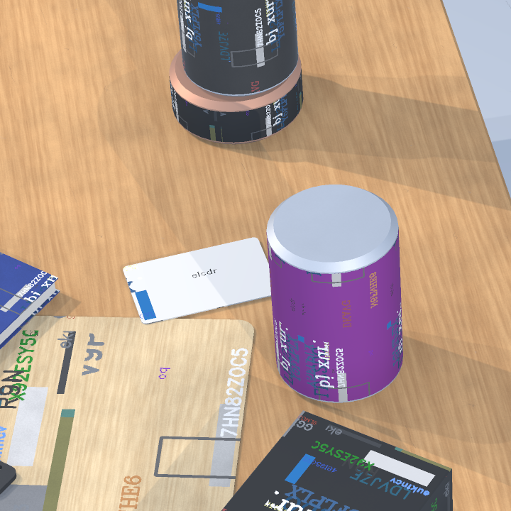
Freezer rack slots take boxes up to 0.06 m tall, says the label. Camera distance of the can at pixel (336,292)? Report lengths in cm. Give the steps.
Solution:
Actual span: about 12.6 cm
Opposite edges: (329, 184), (344, 402)
Apparent span = sqrt((344 - 329)^2 + (402 - 184)^2) = 219 px
Focal length: about 2930 px
Depth = focal length * actual span / apparent span = 2930 * 12.6 / 219 = 168.6 cm
